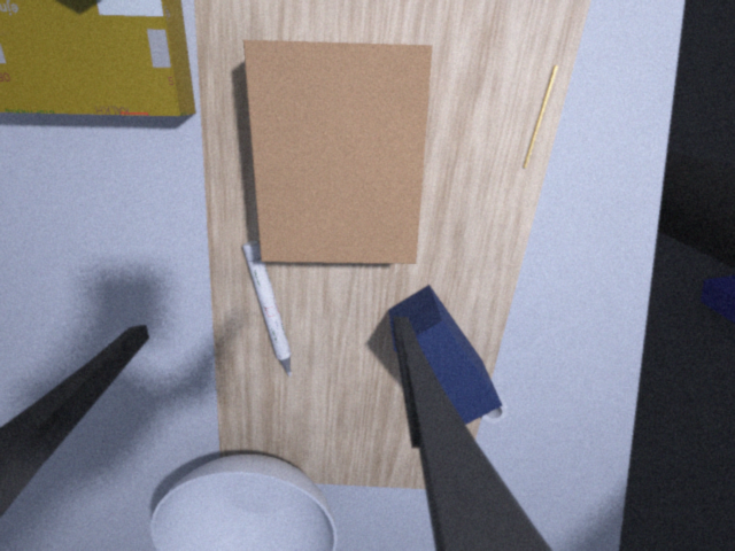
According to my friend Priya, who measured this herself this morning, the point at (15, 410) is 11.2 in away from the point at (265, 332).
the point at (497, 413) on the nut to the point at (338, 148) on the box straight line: 12.6 in
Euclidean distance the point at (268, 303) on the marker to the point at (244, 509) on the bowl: 11.2 in
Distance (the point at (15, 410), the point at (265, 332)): 11.2 in
